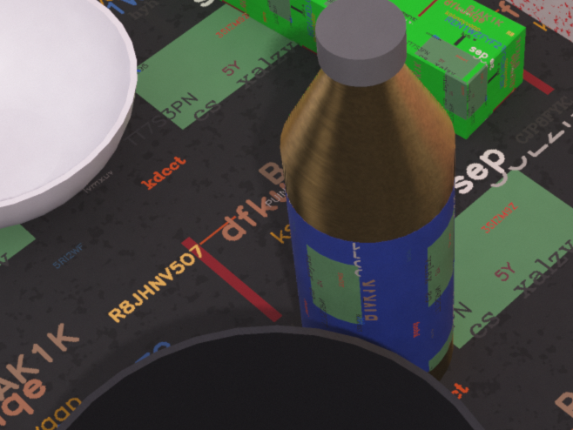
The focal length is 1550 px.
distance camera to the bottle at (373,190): 532mm.
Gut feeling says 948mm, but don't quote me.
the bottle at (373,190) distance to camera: 532mm.
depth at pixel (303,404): 589mm.
